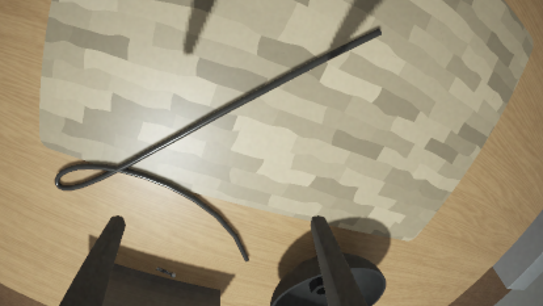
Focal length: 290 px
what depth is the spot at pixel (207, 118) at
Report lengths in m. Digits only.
0.192
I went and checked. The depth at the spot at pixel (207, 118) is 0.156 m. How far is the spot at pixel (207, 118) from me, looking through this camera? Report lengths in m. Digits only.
0.156
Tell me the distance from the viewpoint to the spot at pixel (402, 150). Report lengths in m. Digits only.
0.19
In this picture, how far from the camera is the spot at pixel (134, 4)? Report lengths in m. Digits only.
0.121
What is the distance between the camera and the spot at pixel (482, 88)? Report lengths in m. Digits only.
0.173
